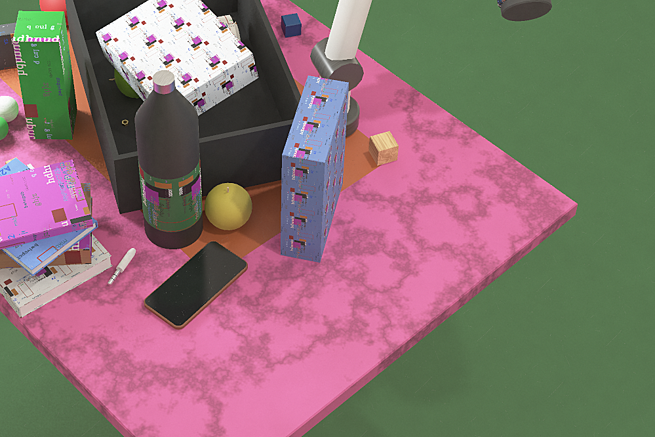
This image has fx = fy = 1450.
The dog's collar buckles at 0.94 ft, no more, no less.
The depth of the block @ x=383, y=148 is 7.3 ft.
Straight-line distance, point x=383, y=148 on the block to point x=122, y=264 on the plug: 1.5 ft.
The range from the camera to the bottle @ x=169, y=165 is 6.6 ft.
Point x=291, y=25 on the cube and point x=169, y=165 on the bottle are 1.7 ft apart.
